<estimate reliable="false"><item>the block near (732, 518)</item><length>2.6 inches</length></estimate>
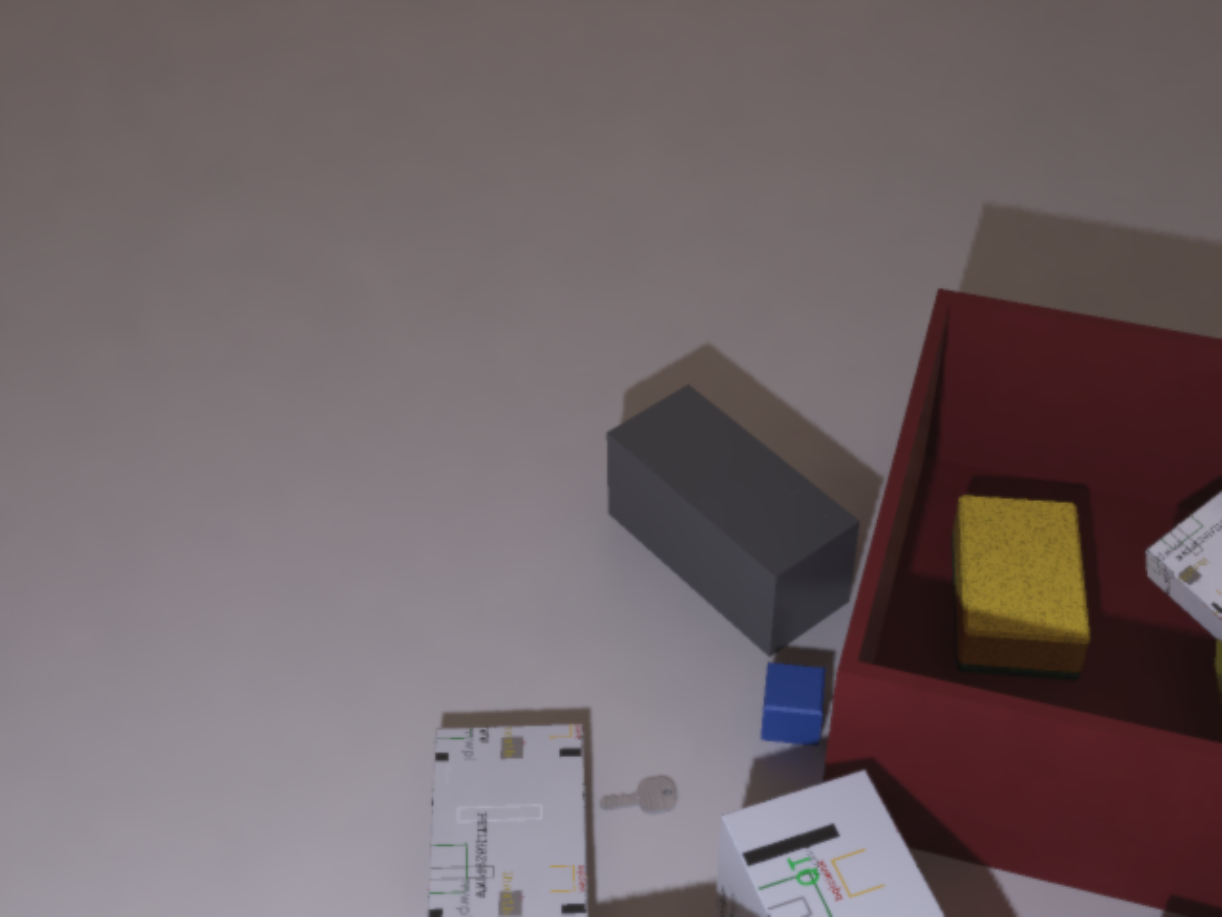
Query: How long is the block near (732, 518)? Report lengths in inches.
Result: 5.8
